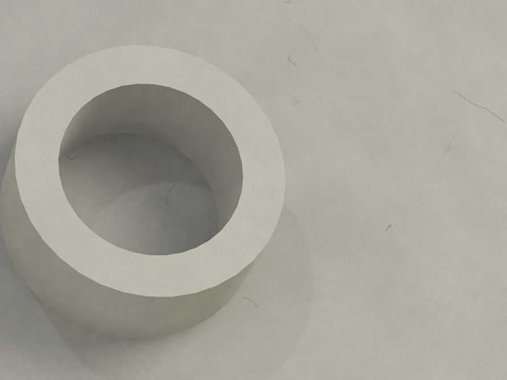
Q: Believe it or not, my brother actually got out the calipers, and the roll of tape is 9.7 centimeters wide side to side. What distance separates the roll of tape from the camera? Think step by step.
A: True span ~ 9.7 cm (as stated)
Opposite edges: (13, 148), (270, 237)
Apparent span = sqrt((270 - 13)**2 + (237 - 148)**2) = 272 px
Focal length ~ 2450 px
Distance = focal length * true span / apparent span = 2450 * 9.7 / 272 = 87.4 cm
